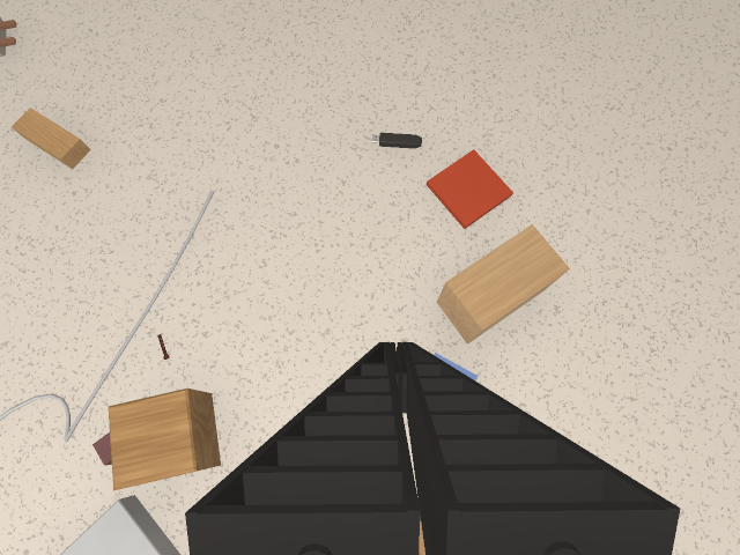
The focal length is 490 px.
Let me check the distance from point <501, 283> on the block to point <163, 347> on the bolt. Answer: 27.5 centimeters
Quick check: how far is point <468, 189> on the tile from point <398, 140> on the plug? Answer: 8 centimeters
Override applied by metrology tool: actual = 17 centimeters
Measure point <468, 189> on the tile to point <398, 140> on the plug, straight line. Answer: 17 centimeters
